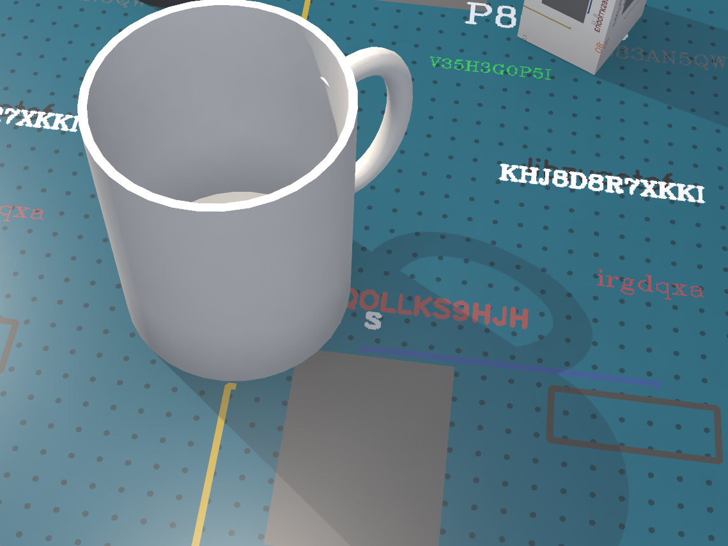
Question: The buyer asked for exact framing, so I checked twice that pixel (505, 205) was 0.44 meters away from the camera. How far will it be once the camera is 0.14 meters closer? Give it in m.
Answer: 0.3 meters

